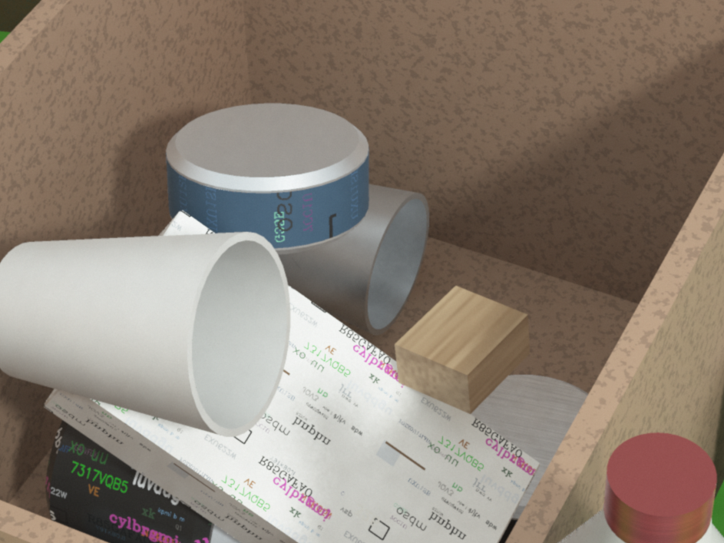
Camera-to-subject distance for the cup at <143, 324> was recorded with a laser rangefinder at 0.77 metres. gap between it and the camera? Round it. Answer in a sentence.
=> That's 0.77 metres.
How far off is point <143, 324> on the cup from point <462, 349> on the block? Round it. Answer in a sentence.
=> It comes to 0.16 metres.
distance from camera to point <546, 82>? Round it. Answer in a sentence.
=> That's 1 metre.
